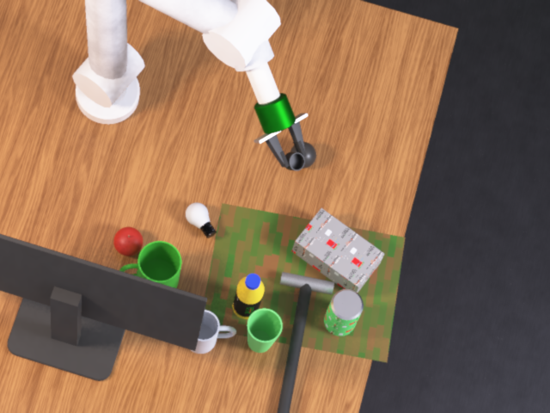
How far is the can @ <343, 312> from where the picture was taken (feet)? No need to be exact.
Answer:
about 13 feet
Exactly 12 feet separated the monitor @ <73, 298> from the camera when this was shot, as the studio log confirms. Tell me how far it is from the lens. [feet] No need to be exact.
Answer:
12 feet
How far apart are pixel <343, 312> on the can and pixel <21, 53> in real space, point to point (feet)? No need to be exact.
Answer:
about 3 feet
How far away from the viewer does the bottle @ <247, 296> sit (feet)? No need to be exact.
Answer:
about 13 feet
